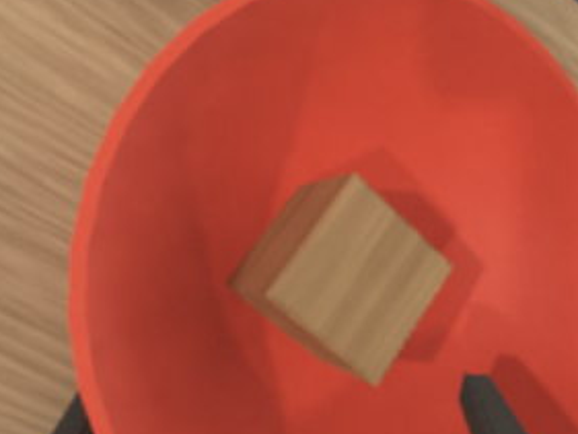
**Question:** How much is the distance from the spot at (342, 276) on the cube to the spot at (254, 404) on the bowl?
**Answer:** 0.051 meters.

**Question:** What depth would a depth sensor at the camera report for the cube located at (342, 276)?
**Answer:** 0.129 meters.

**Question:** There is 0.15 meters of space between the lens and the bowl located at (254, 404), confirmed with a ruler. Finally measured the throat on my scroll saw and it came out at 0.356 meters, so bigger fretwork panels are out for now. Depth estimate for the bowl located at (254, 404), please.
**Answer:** 0.15 meters.

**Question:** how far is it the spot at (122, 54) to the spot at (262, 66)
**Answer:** 0.041 meters.

